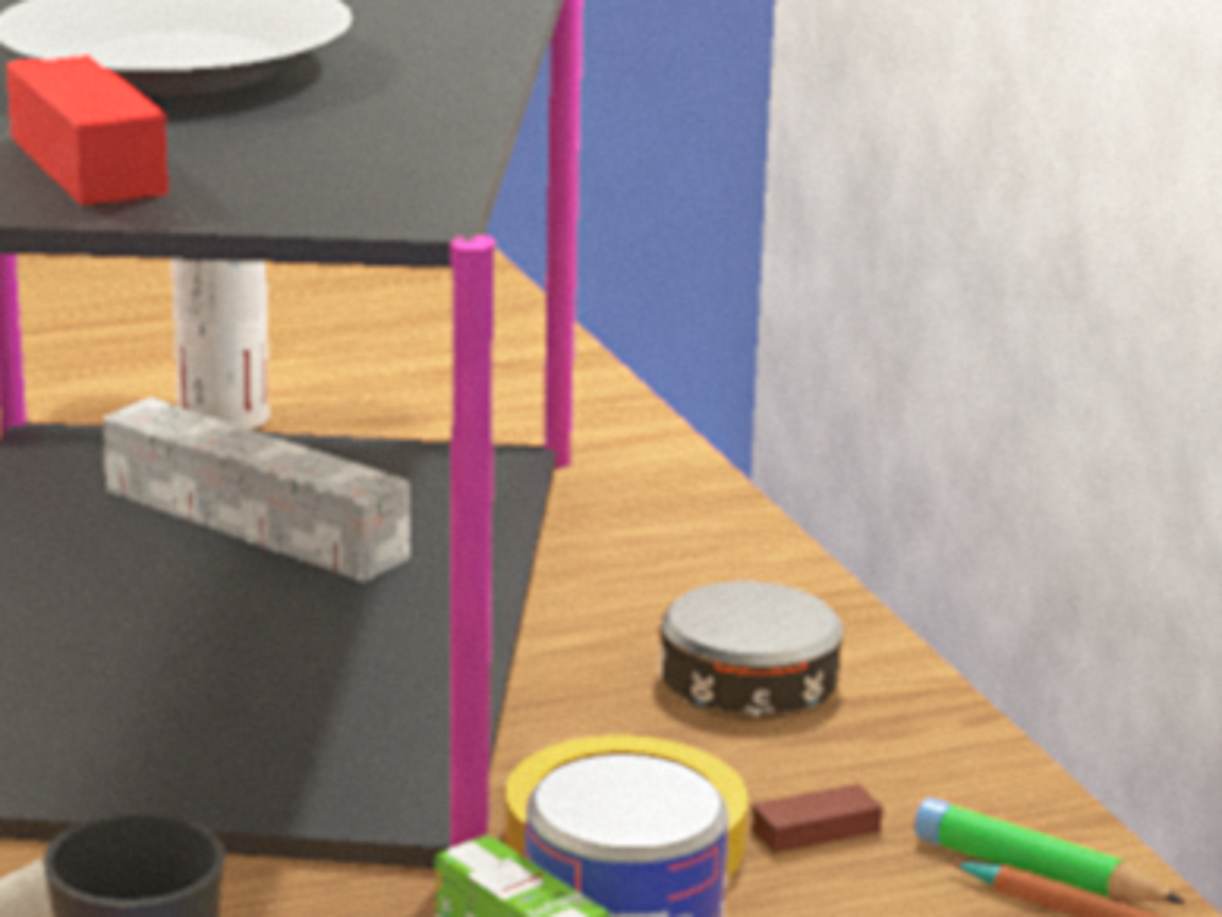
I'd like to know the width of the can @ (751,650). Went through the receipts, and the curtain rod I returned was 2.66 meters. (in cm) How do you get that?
Depth ≈ 136.0 cm
Edges: (659, 652), (839, 652)
Apparent size = 839 - 659 = 180 px
Focal length ≈ 2920 px
Real size = depth * apparent size / focal length = 136.0 * 180 / 2920 = 8.4 cm
